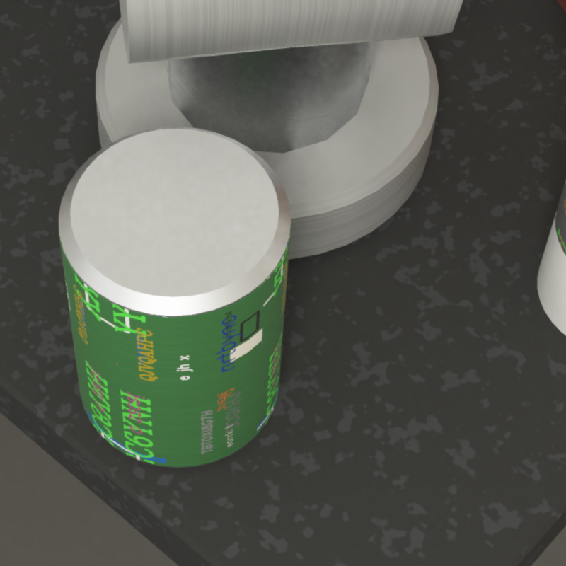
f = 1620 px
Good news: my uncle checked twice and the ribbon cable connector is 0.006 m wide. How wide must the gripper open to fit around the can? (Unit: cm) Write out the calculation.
Depth ~ 52.5 cm
Edge pixels: (67, 289), (284, 305)
Span in the image = sqrt((284 - 67)**2 + (305 - 289)**2) = 218 px
Physical span = depth * span in the image / focal length = 52.5 * 218 / 1620 = 7.1 cm
